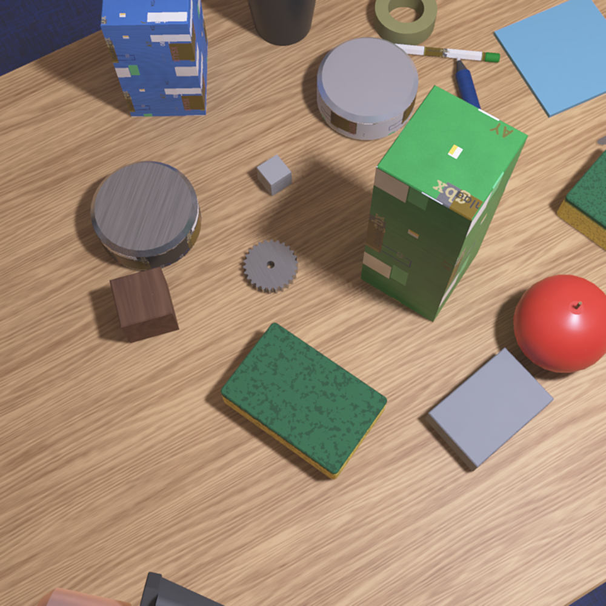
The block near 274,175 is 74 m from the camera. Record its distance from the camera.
That 74 m doesn't fit this picture. I'd estimate 73.7 centimeters.
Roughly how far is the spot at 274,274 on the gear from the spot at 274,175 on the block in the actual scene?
~8.4 centimeters
